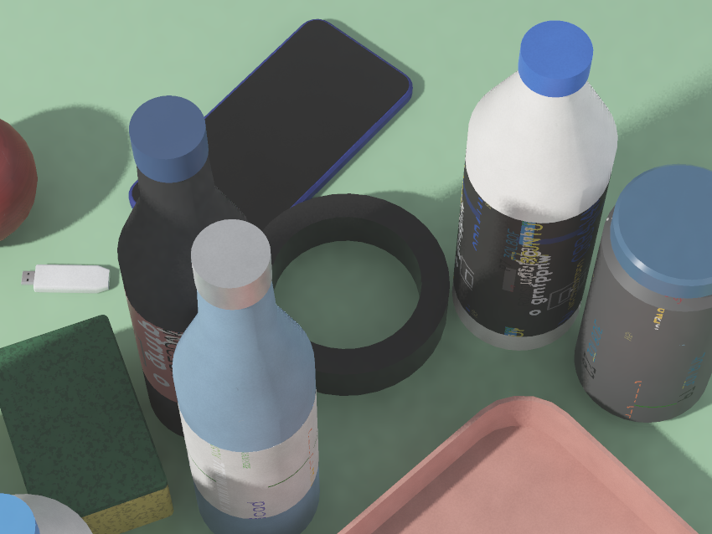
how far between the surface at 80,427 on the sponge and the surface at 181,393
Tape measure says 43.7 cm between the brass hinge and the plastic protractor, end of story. 11.8 cm.
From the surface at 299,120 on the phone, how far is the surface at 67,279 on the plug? 15.3 cm.
